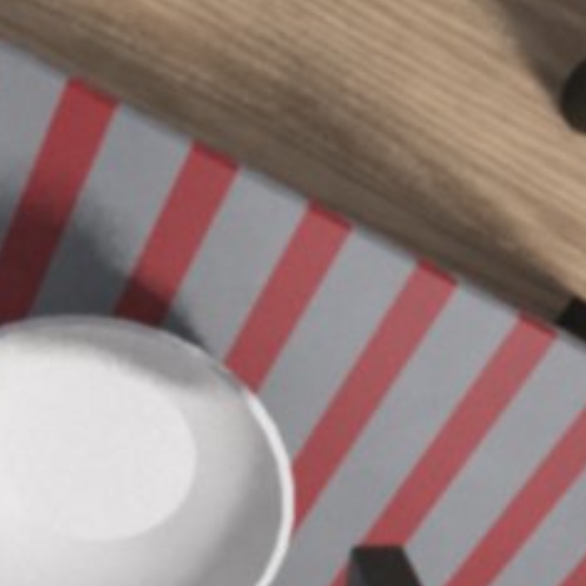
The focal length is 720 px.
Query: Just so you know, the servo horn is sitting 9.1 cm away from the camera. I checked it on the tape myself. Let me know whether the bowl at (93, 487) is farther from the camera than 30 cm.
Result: No.
